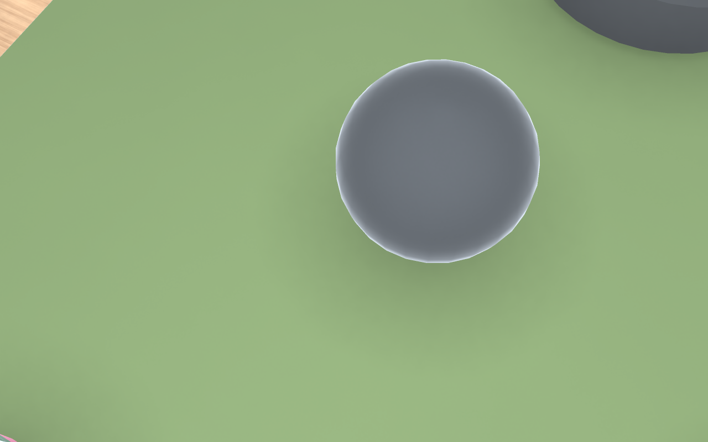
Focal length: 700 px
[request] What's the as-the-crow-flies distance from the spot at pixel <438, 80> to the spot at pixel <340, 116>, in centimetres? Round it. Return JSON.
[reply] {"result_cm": 8}
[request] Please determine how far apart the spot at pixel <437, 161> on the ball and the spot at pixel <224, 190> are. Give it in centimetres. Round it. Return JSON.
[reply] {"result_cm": 10}
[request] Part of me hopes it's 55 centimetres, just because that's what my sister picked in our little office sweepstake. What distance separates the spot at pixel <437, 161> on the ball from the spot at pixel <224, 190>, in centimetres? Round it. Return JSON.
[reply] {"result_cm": 10}
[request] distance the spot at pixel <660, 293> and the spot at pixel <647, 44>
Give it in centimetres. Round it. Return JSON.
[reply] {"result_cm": 10}
